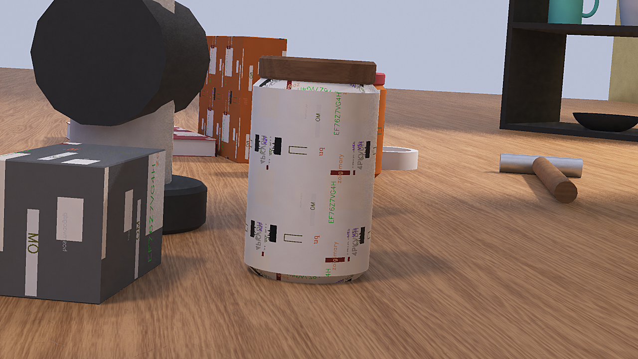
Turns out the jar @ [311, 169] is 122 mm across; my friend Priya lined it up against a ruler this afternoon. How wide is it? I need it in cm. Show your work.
True size = 12.2 cm, as given
So the width is 12.2 cm.
